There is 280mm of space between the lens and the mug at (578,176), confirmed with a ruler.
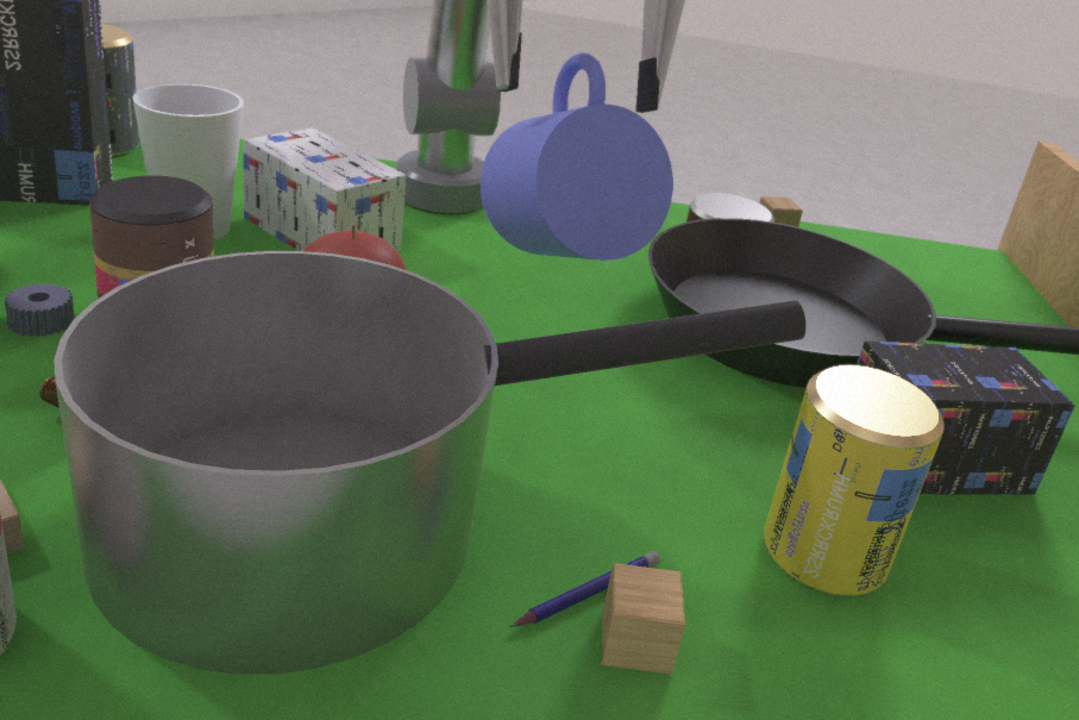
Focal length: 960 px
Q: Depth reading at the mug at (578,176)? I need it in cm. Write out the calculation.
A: Depth = 28.0 cm (your figure)
Answer: 28.0 cm
